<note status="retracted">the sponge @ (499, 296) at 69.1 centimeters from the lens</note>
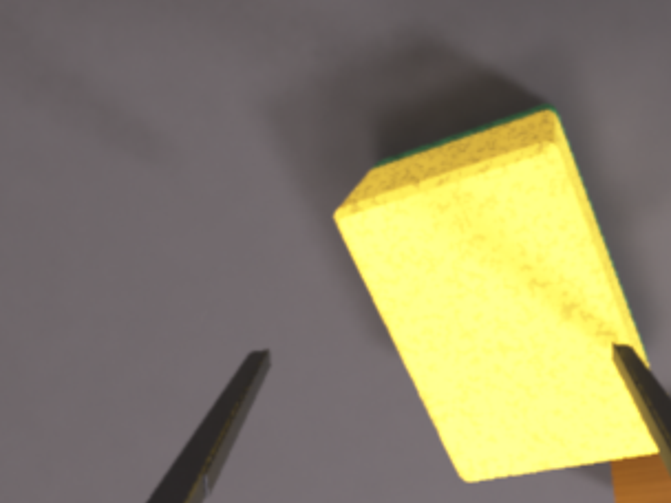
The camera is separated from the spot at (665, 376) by 16.9 centimeters.
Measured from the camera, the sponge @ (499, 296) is 13.4 centimeters away.
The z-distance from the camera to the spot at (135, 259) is 22 centimeters.
